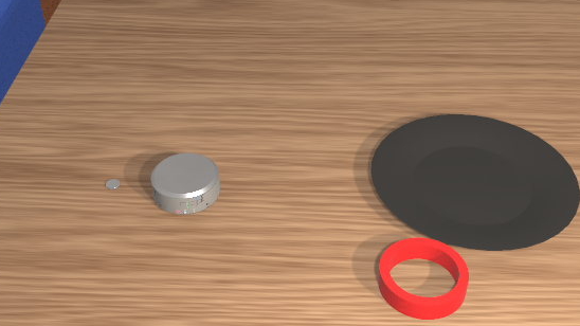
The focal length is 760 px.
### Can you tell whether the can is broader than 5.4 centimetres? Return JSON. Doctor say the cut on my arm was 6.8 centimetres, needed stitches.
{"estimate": true}

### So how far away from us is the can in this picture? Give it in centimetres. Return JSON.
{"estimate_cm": 93.6}

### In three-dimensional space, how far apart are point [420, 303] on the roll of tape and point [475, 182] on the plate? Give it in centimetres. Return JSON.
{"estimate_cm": 23.4}

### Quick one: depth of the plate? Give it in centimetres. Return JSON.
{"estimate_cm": 97.5}

